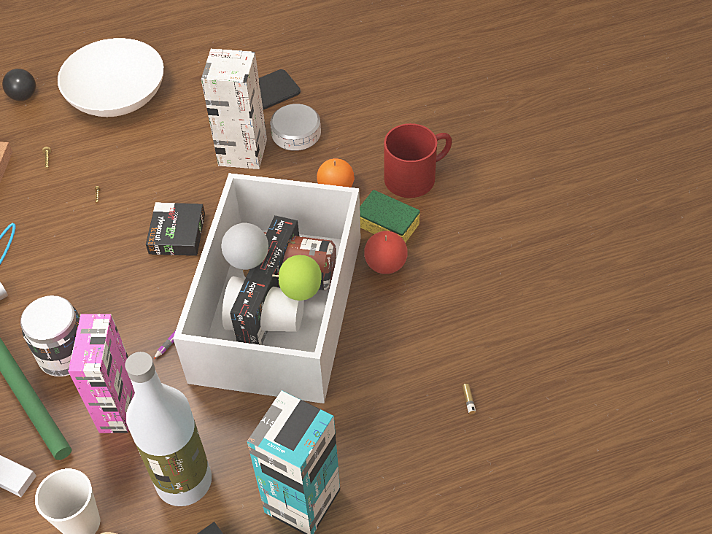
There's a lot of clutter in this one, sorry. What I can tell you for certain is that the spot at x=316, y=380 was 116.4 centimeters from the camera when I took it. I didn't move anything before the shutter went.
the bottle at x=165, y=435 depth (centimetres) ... 100.1
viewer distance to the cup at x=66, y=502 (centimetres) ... 111.3
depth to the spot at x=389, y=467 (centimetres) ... 115.3
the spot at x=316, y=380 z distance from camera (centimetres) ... 116.4
